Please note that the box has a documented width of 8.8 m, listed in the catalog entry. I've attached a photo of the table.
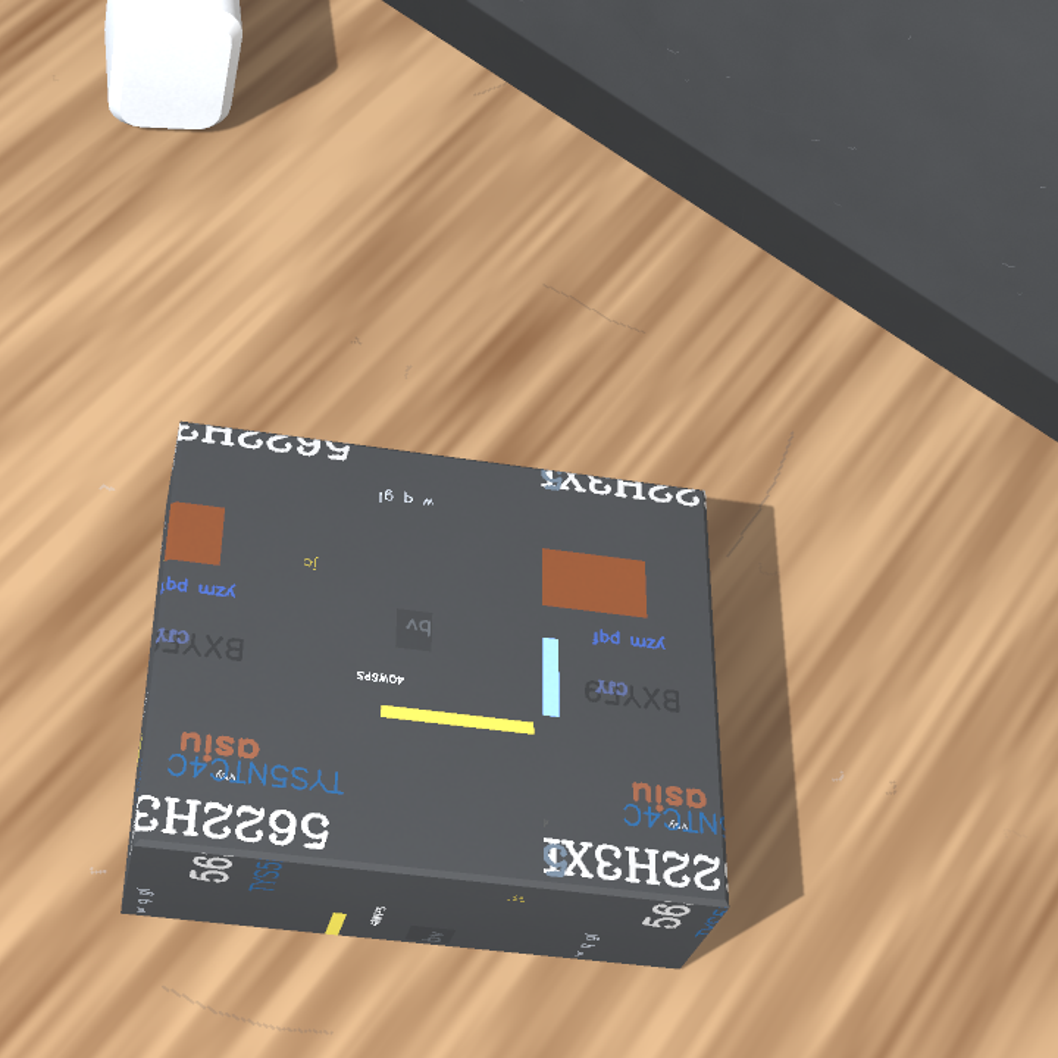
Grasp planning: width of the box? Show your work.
8.8 m can't be right, so I'll go by the picture.
Distance from the camera ~ 32.0 cm
Endpoints: (149, 667), (717, 730)
Apparent span = sqrt((717 - 149)**2 + (730 - 667)**2) = 571 px
Focal length ~ 2100 px
True span = distance from the camera * apparent span / focal length = 32.0 * 571 / 2100 = 8.7 cm
